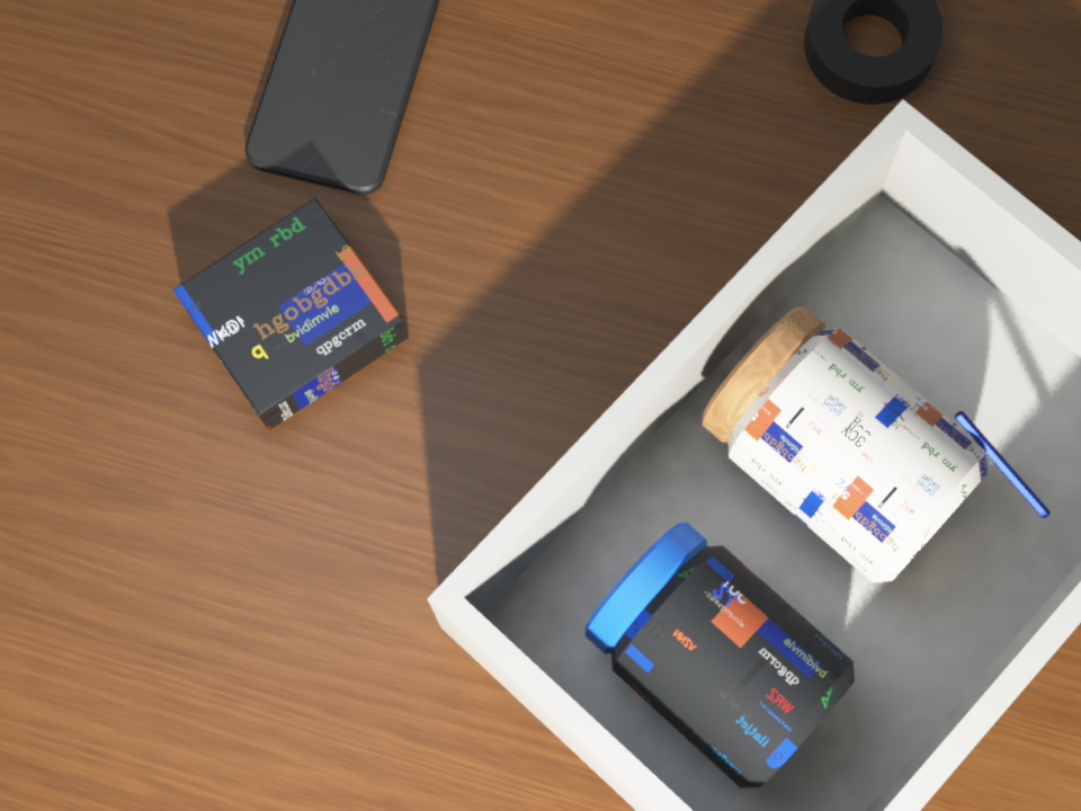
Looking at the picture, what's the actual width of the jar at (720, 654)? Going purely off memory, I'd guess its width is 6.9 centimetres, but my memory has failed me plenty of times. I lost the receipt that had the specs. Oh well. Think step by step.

Distance ≈ 74.8 cm
Edges: (662, 715), (774, 590)
Size in pixels = √((774 − 662)² + (715 − 590)²) = 168 px
Focal length ≈ 1810 px
Physical size = distance × size in pixels / focal length = 74.8 × 168 / 1810 = 6.9 cm
